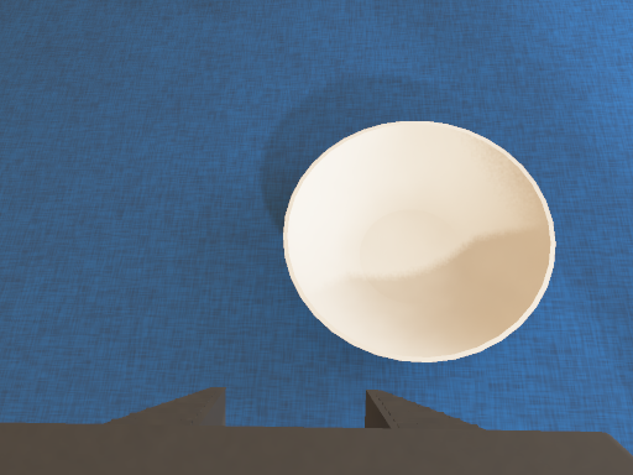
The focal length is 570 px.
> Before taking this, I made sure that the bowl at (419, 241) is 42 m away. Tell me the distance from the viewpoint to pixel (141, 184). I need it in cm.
It's 47 cm away.
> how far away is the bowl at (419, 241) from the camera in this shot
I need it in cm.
About 42 cm, going by the photo. Is 42 m a typo?
